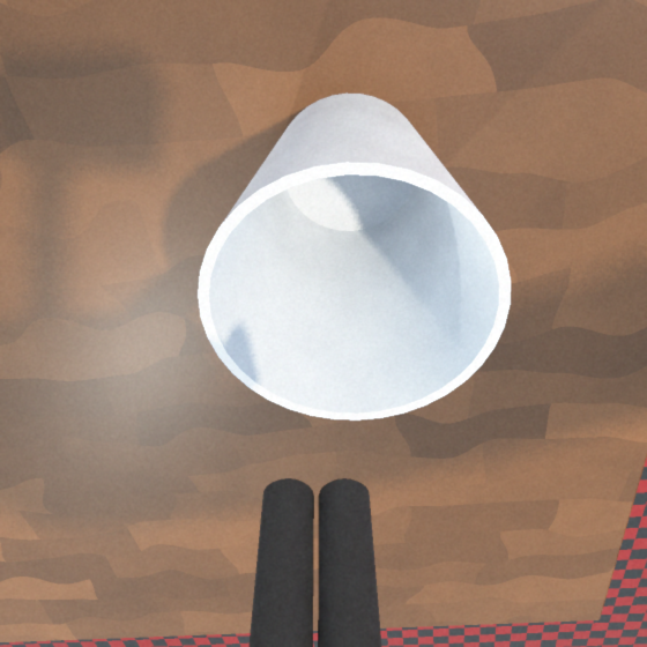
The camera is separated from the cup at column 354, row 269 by 248 mm.
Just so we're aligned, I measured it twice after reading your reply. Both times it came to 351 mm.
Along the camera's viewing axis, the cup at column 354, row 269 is 351 mm out.
